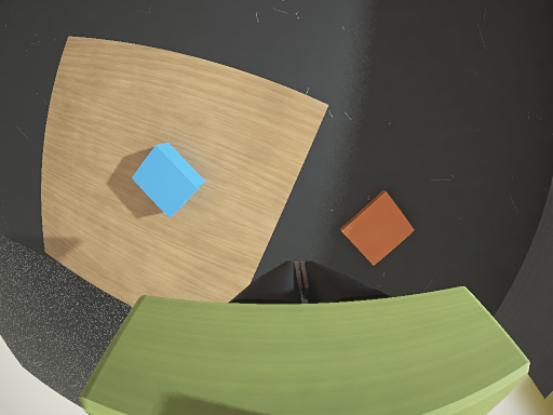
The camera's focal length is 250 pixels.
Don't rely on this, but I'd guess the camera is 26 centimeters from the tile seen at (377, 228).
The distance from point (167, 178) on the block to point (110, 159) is 9.7 centimeters.
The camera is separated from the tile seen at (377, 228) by 24.8 centimeters.
